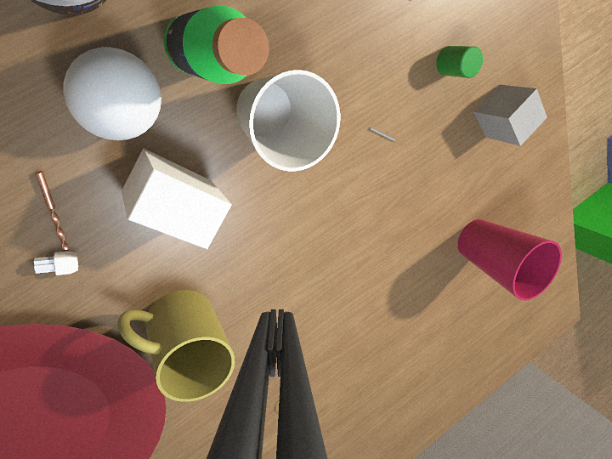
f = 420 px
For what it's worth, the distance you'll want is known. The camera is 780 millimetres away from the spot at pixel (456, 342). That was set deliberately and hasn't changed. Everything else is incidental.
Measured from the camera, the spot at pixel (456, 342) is 780 millimetres away.
